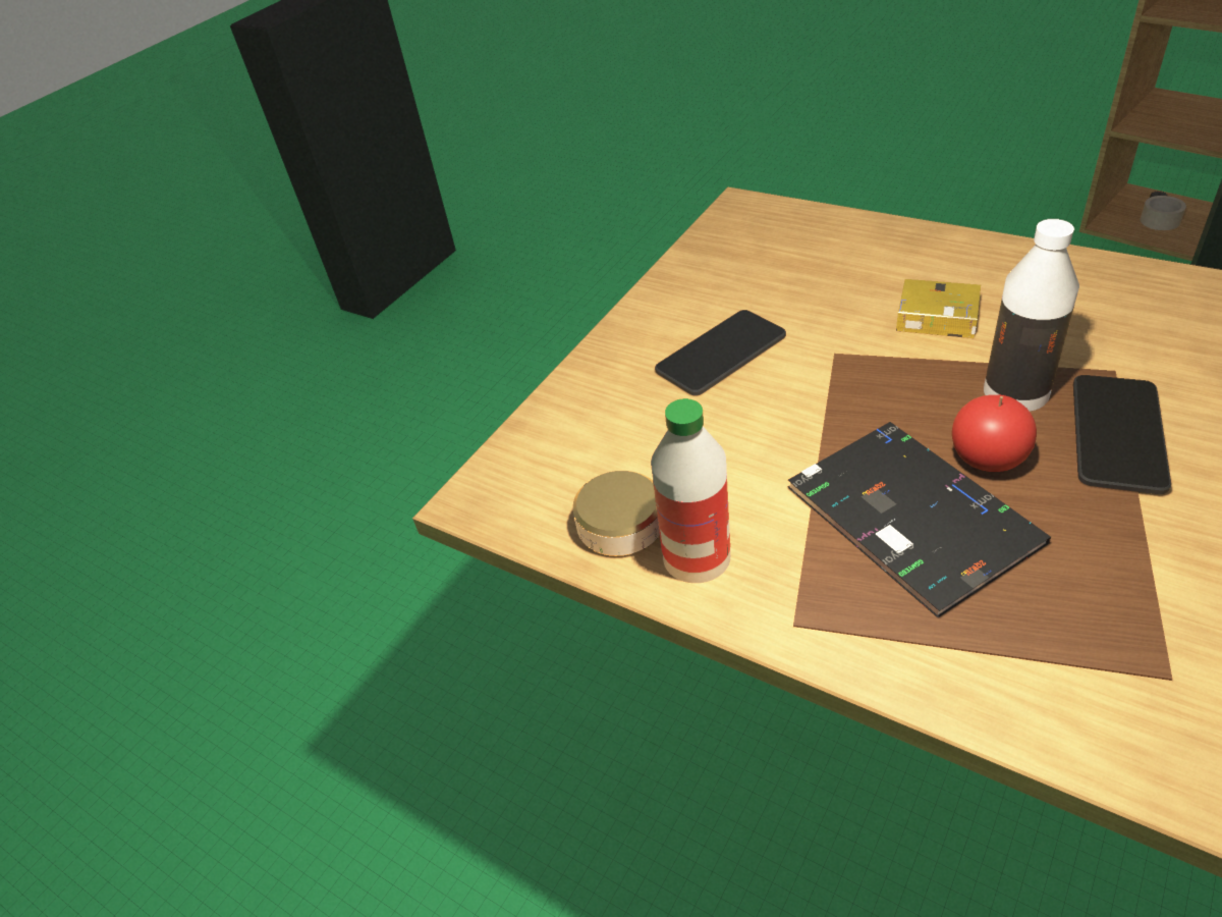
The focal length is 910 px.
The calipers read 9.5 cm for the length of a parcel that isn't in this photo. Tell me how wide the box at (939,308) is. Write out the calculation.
Depth ~ 101.7 cm
Edges: (900, 304), (977, 311)
Size in the image = sqrt((977 - 900)**2 + (311 - 304)**2) = 77 px
Physical size = depth * size in the image / focal length = 101.7 * 77 / 910 = 8.6 cm
